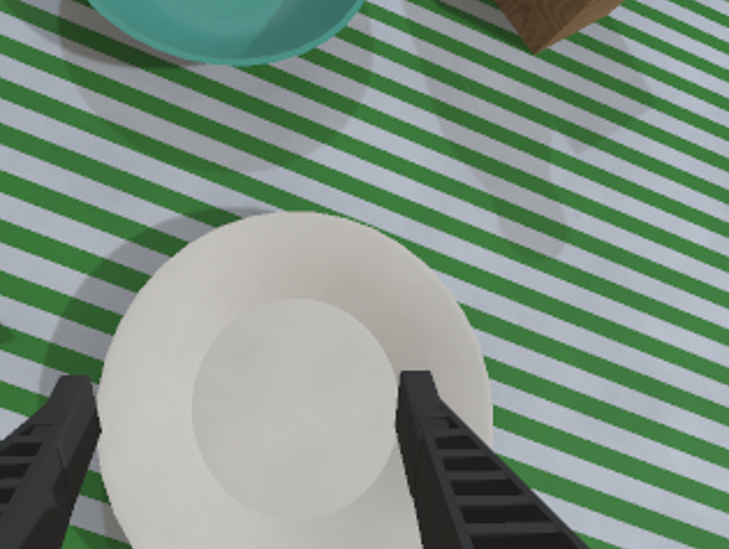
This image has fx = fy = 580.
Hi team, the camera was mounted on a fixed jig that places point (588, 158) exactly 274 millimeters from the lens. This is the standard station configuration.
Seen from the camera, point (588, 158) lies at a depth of 274 millimeters.
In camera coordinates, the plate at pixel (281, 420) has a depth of 204 millimeters.
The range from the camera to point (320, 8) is 234 millimeters.
